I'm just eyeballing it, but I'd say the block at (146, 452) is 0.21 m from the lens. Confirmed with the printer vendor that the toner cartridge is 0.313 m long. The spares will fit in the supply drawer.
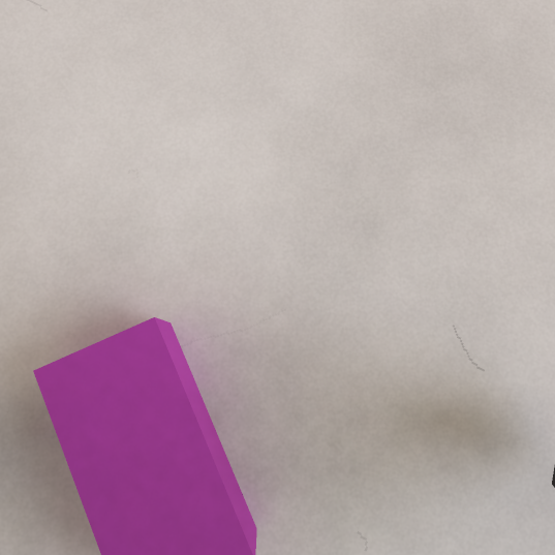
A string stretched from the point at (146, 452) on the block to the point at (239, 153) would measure 0.063 m.
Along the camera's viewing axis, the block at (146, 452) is 0.082 m out.
